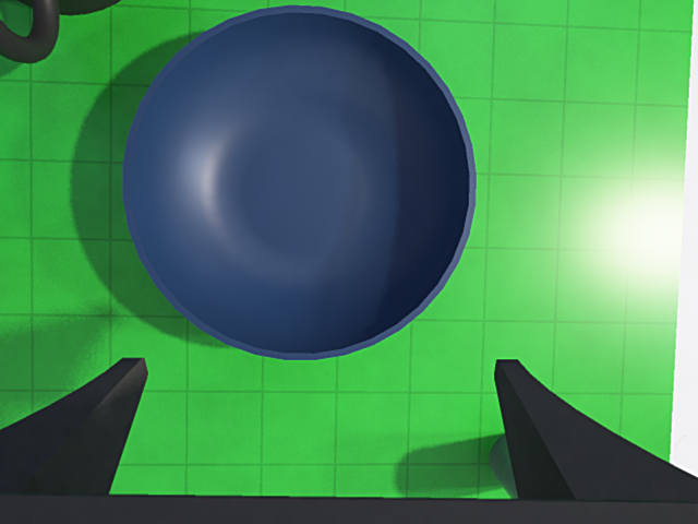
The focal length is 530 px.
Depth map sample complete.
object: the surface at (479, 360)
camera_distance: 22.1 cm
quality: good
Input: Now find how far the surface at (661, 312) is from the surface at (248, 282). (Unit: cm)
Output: 17.2 cm
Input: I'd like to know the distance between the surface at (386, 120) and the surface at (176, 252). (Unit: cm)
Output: It comes to 9.3 cm.
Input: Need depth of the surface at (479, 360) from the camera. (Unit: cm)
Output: Depth: 22.1 cm.
